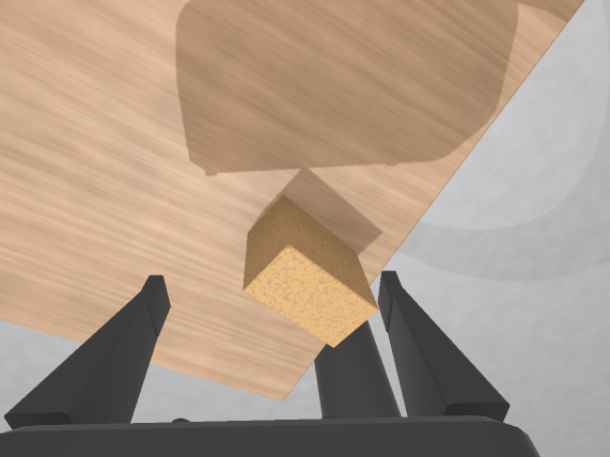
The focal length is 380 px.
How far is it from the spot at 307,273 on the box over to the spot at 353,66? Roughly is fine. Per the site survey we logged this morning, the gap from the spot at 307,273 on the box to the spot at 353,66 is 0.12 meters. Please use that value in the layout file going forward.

0.12 meters

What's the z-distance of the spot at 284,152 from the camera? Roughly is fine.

approximately 0.24 meters

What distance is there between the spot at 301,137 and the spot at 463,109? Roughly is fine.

approximately 0.1 meters

